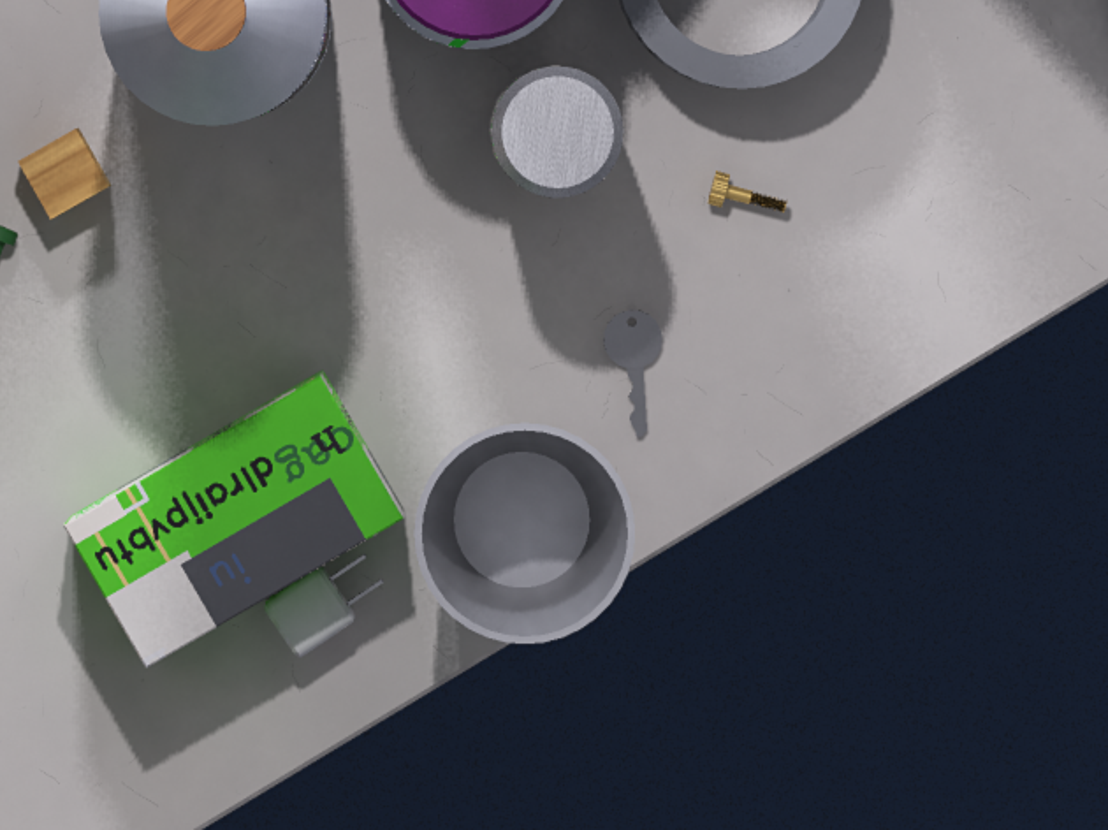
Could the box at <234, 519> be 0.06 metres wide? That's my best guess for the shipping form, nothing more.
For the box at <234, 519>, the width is 0.07 metres.
